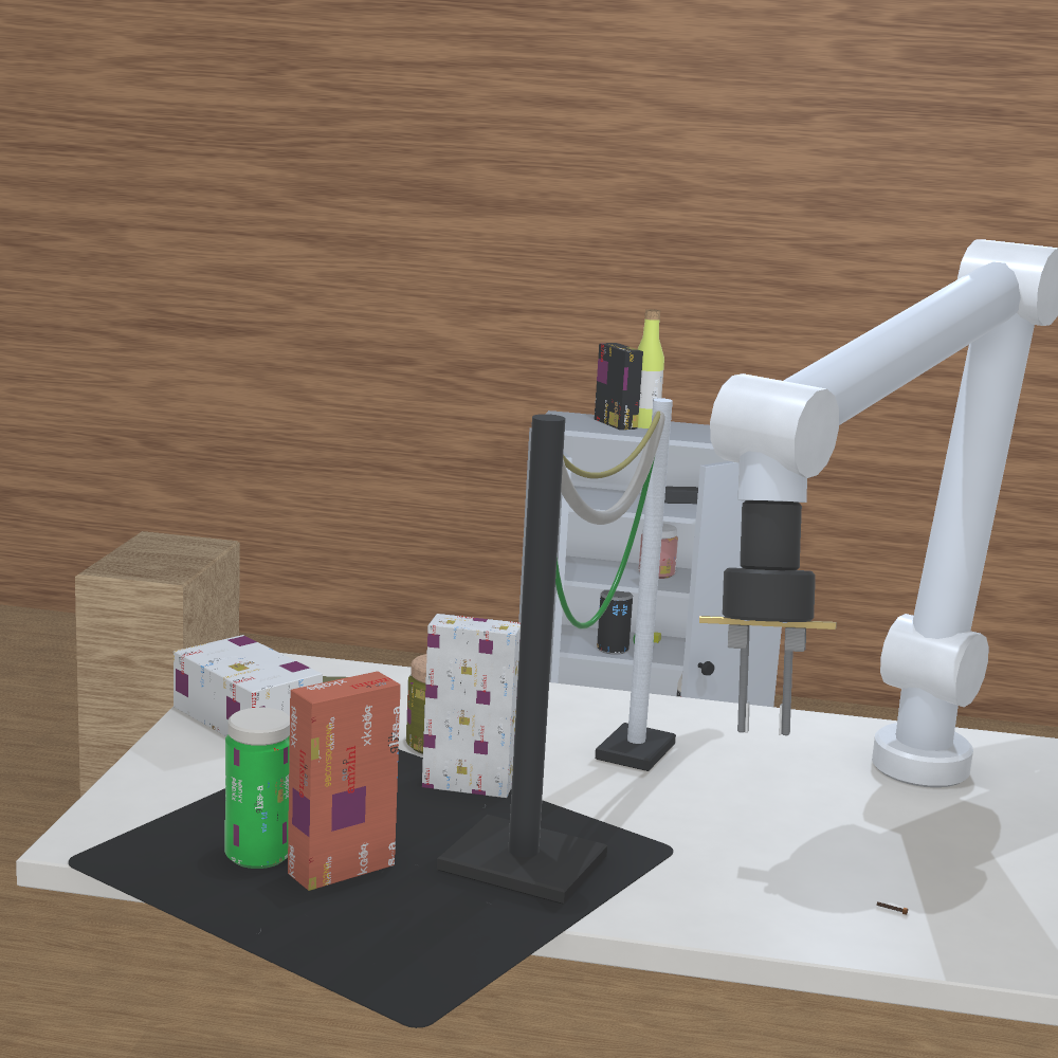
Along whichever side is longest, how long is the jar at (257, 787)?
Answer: Maybe 0.15m.
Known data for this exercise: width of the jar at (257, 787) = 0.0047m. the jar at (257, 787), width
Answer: Roughly 0.06m. The 0.0047m figure must have the wrong number or unit.
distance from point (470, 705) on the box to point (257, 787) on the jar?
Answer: approx 0.27m
